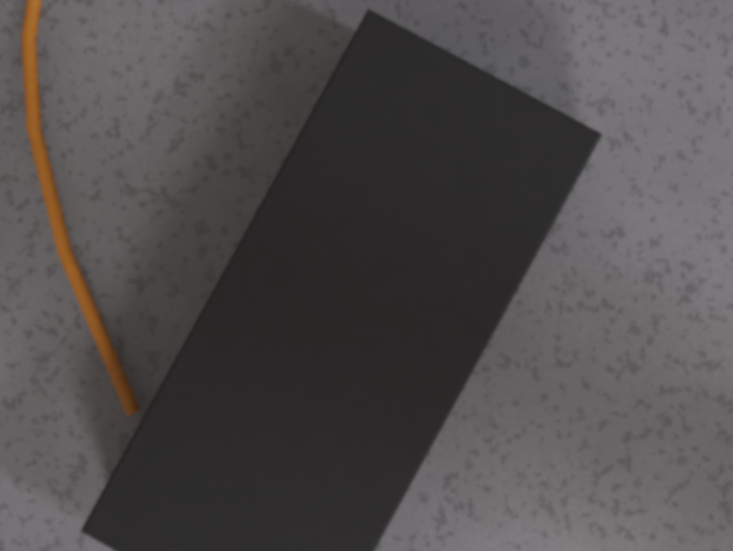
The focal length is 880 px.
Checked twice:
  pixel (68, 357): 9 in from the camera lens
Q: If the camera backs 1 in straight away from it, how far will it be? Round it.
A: That would be 10 in.
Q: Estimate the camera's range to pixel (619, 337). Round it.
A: It's 9 in away.
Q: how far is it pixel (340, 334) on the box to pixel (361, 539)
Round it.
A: Straight line: 2 in.
